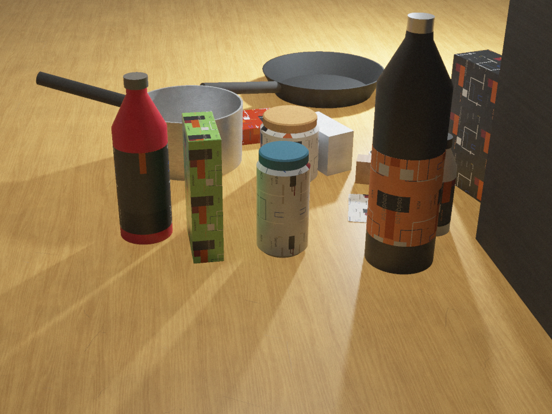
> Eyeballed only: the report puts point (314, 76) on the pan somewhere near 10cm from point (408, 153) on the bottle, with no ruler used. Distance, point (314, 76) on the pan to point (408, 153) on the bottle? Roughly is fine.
Around 77cm.
